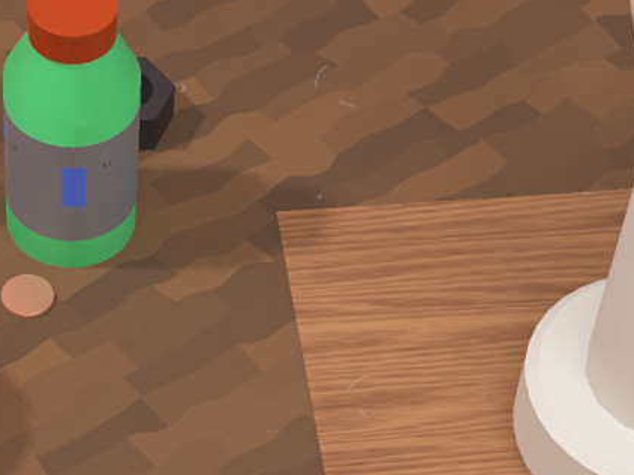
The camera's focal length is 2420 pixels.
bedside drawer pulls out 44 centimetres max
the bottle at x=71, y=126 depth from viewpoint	81 centimetres
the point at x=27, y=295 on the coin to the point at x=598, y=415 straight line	20.6 centimetres
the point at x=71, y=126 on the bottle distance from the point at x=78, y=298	7.6 centimetres
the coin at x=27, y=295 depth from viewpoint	85.4 centimetres
